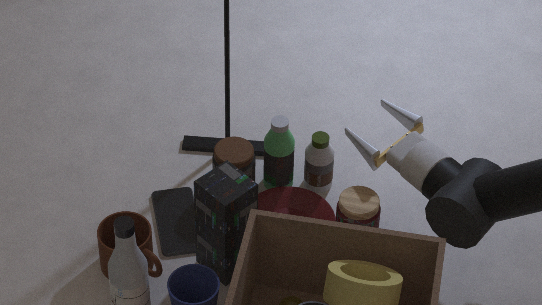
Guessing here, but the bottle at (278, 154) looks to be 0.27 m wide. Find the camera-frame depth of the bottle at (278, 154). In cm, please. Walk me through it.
Actual size ≈ 5.1 cm
Opposite edges: (263, 151), (293, 152)
Size in the image = sqrt((293 - 263)^2 + (152 - 151)^2) = 30 px
Focal length ≈ 1340 px
Distance = focal length * actual size / size in the image = 1340 * 5.1 / 30 = 227.8 cm
